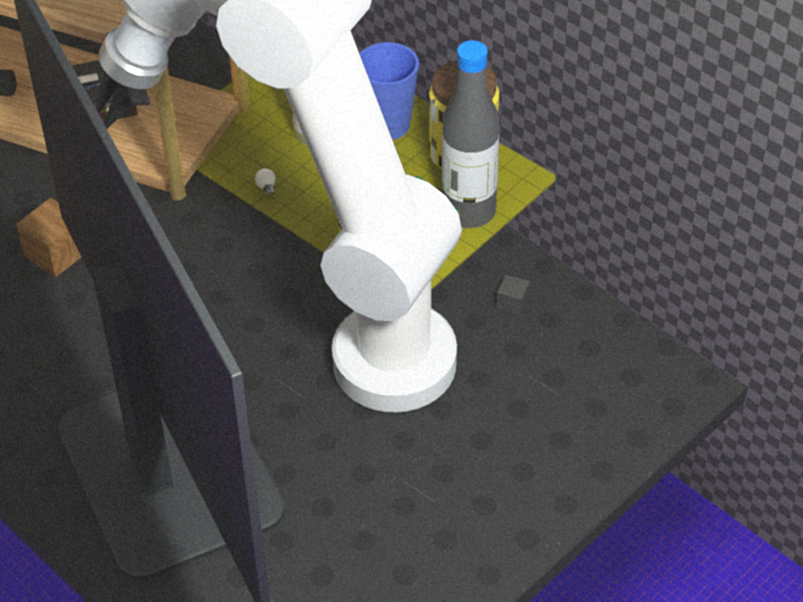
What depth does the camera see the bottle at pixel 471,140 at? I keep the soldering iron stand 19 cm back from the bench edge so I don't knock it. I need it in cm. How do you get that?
Real size: about 5.9 cm
Opposite edges: (442, 134), (498, 134)
Size in the image = 498 - 442 = 56 px
Focal length: about 1790 px
Depth = focal length * real size / size in the image = 1790 * 5.9 / 56 = 188.6 cm
